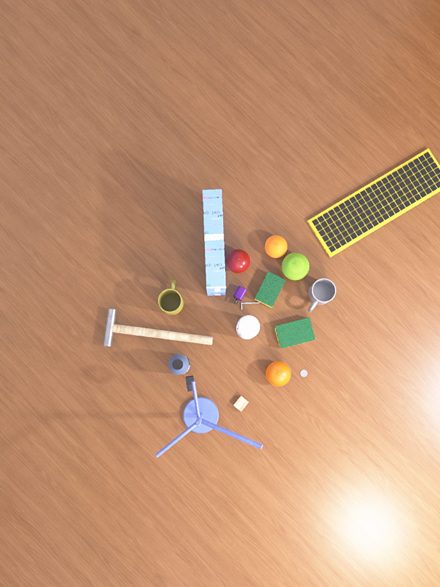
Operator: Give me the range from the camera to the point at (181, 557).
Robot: It's about 2.03 metres away.
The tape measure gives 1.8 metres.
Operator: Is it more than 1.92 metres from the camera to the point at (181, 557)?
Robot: no
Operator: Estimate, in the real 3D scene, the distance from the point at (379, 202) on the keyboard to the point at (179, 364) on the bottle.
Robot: I get 0.69 metres.
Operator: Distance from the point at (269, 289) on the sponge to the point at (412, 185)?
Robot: It comes to 0.48 metres.
